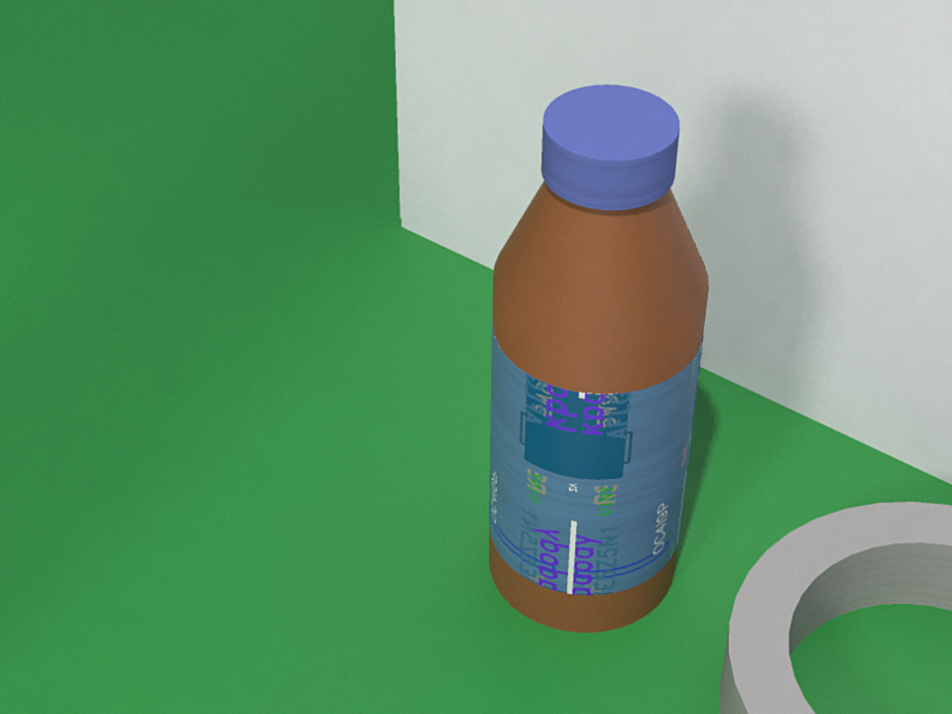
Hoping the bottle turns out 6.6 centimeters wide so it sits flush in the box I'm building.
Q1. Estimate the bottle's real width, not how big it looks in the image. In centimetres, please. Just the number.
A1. 4.9

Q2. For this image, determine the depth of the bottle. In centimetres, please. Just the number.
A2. 39.1

